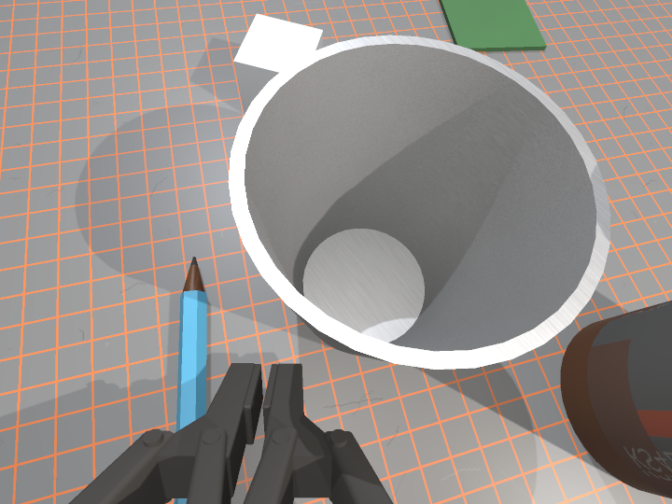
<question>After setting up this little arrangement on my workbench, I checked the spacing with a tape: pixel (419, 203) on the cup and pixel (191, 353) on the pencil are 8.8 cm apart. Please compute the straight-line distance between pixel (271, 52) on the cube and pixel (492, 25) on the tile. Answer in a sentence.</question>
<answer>I get 13 cm.</answer>
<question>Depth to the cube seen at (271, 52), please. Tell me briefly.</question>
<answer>14.2 cm.</answer>
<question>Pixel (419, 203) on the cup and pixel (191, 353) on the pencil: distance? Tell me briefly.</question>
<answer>Using the given value, 8.8 cm.</answer>
